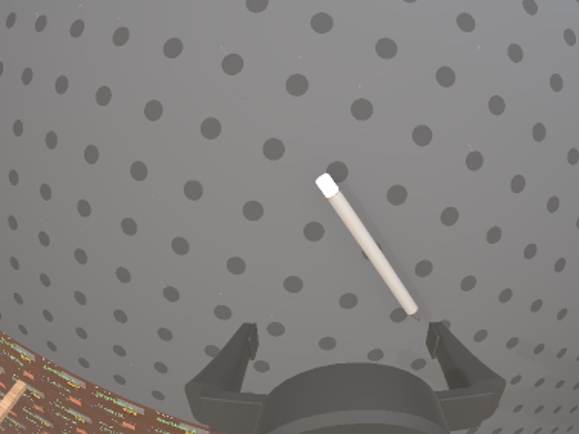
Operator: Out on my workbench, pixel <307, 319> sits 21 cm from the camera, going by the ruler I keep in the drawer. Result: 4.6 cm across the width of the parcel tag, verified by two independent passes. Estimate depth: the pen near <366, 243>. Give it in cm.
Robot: The depth is 18.3 cm.
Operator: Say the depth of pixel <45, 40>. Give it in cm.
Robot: That's 16.1 cm.
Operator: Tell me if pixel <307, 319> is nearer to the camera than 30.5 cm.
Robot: yes
